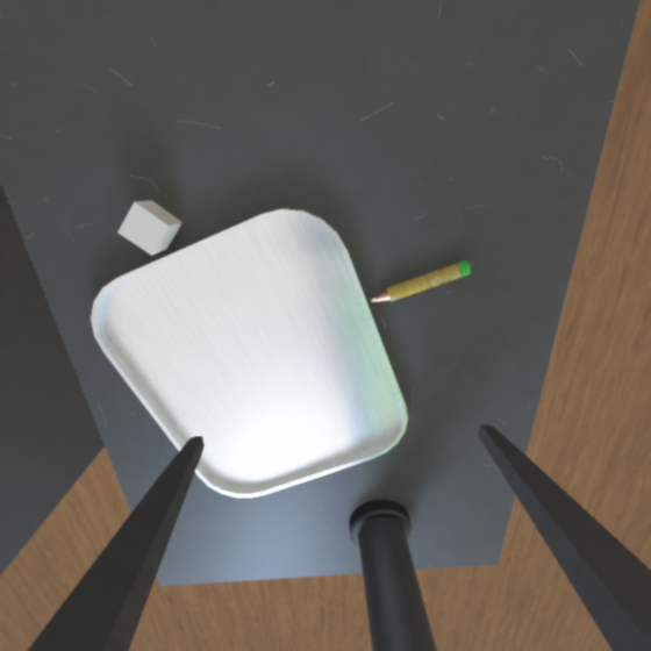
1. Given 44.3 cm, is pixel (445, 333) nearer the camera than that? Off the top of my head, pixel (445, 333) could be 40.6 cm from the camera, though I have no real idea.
Yes.
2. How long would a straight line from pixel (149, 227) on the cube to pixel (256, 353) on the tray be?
16.4 cm.
